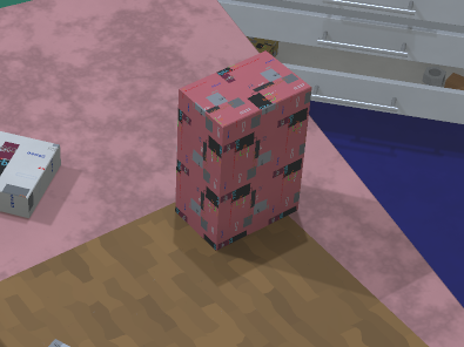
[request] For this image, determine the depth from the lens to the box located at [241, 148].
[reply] 122 cm.
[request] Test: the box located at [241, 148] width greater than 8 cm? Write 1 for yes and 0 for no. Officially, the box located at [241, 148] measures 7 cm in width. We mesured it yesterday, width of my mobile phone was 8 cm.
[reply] 0.
